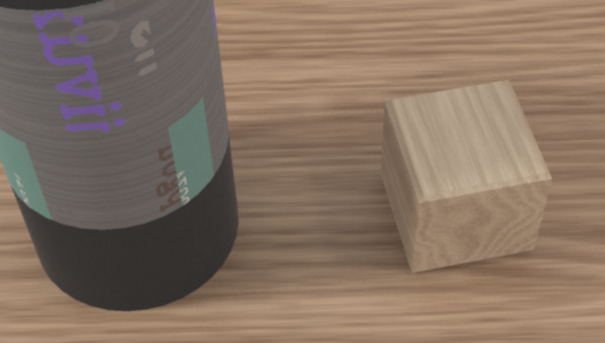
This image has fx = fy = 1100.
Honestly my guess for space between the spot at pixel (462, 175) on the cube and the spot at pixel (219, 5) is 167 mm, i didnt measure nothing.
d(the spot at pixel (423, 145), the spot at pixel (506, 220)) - 31 mm.
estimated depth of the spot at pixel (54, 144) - 251 mm.
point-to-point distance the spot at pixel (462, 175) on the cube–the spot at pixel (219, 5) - 131 mm.
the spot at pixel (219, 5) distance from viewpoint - 382 mm.
